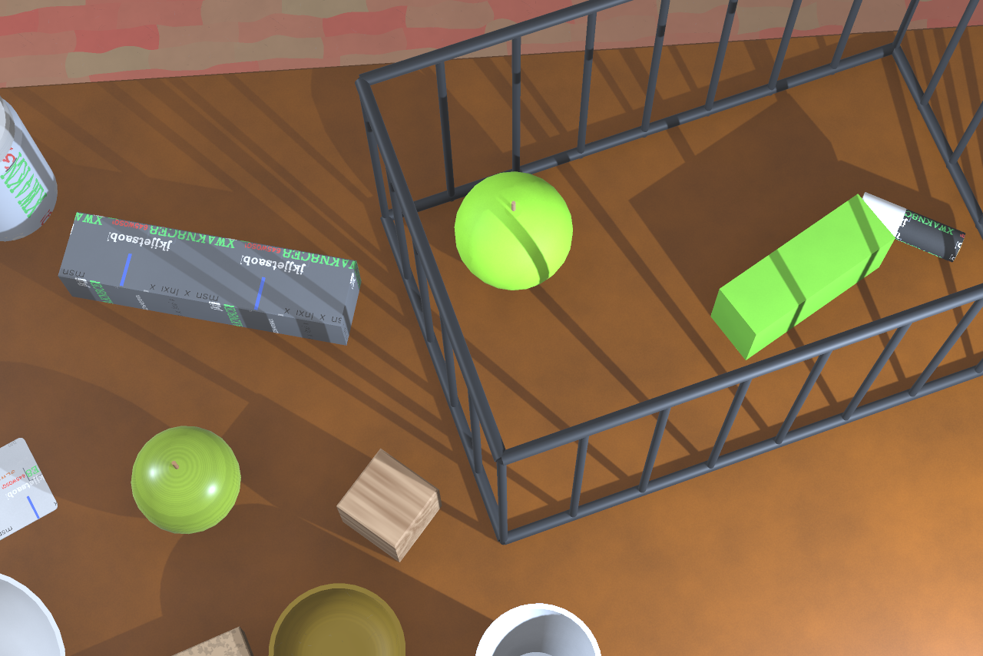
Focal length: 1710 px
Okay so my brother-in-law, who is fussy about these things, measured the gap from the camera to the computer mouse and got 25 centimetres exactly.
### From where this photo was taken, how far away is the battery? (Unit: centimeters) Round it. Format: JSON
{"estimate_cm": 111}

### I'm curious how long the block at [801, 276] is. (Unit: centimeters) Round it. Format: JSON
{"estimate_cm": 12}

